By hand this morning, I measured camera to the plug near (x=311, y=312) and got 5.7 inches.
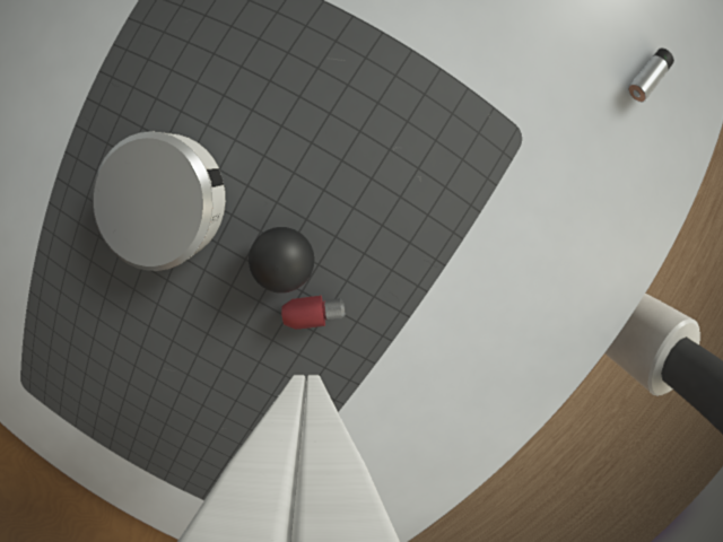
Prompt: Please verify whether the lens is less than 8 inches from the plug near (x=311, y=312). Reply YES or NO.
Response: YES

